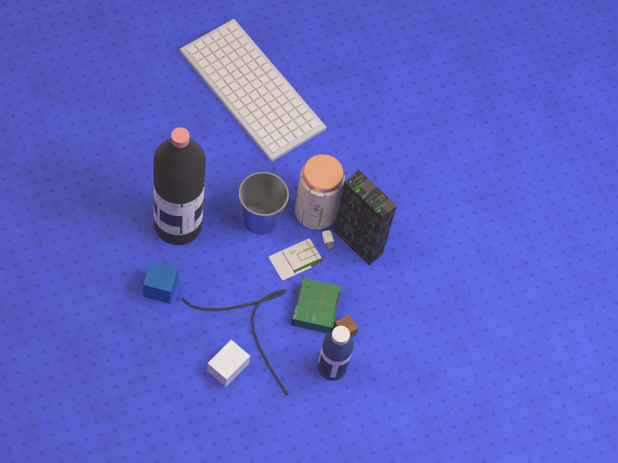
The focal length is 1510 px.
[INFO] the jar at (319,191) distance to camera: 8.7 ft
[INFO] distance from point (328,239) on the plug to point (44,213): 1.7 ft
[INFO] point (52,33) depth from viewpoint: 9.6 ft
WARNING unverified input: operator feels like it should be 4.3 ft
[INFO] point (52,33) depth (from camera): 9.6 ft
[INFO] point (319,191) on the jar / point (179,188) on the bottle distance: 0.8 ft
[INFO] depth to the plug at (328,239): 9 ft
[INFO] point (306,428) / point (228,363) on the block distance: 0.6 ft
